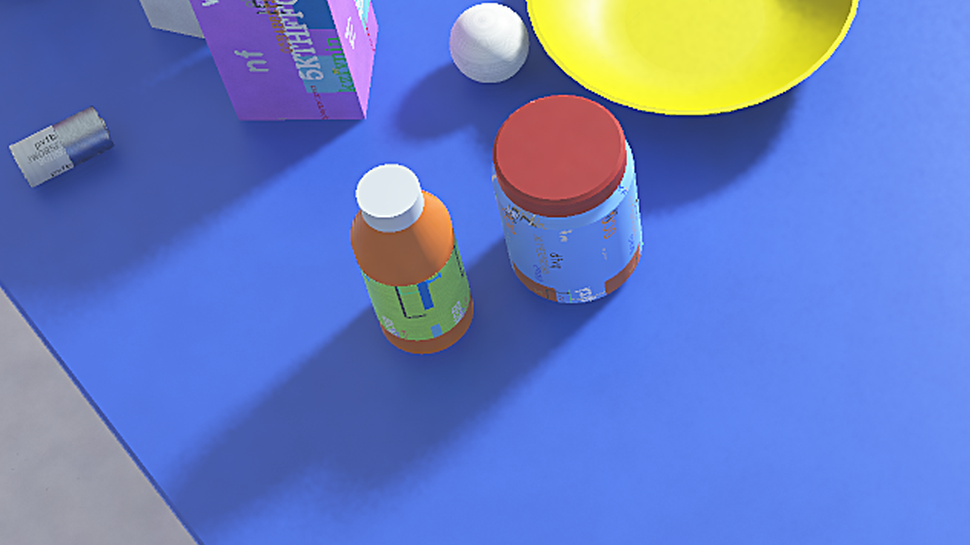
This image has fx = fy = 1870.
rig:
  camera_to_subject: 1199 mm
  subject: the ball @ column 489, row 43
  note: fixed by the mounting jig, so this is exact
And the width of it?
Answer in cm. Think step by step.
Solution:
Depth ~ 119.9 cm (from the question)
Edge pixels: (449, 42), (527, 42)
Span in pixels = 527 - 449 = 78 px
True span = depth * span in pixels / focal length = 119.9 * 78 / 1870 = 5.0 cm
